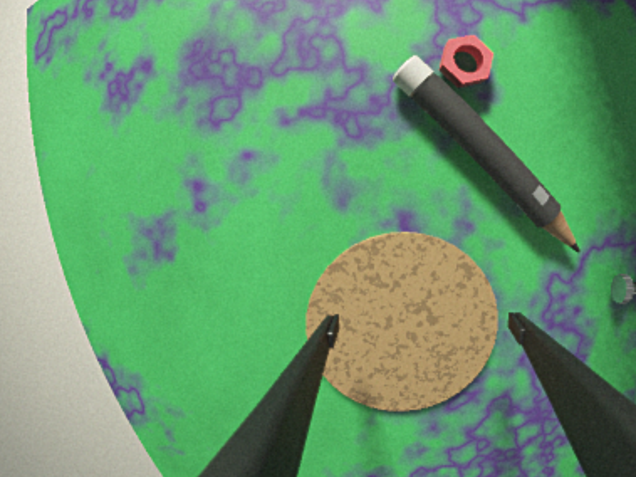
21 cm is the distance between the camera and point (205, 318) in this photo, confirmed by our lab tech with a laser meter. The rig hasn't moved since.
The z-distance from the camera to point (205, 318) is 21 cm.
